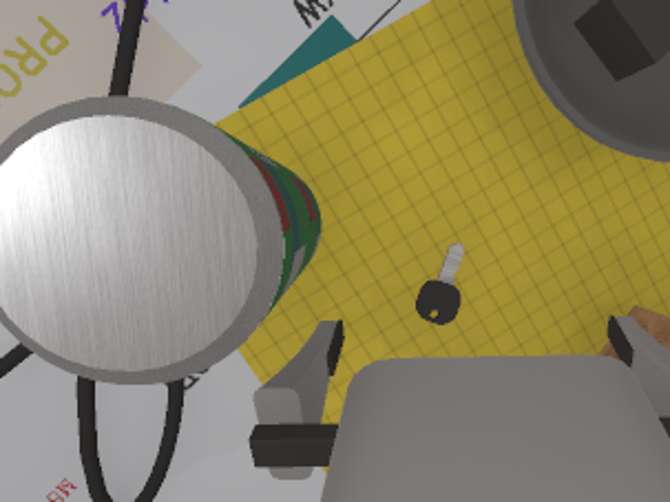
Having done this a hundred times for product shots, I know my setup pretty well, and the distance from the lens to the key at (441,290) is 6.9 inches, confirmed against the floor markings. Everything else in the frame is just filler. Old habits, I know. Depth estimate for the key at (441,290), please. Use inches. 6.9
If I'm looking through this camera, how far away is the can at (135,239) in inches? 3.1
